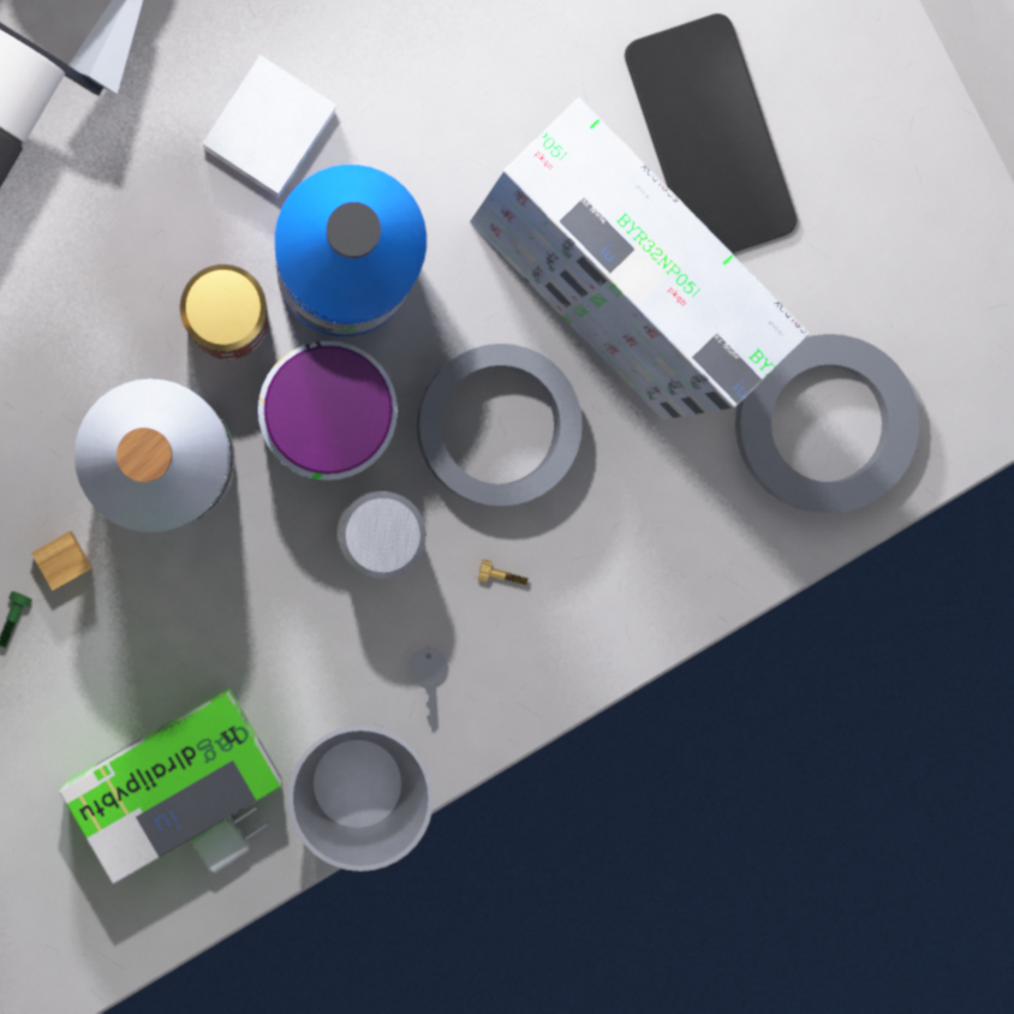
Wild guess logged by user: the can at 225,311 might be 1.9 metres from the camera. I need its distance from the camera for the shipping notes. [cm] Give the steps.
True span ≈ 5.3 cm
Edge pixels: (180, 311), (267, 311)
Span in pixels = 267 - 180 = 87 px
Focal length ≈ 2950 px
Distance from the camera = focal length · true span / span in pixels = 2950 · 5.3 / 87 = 179.7 cm
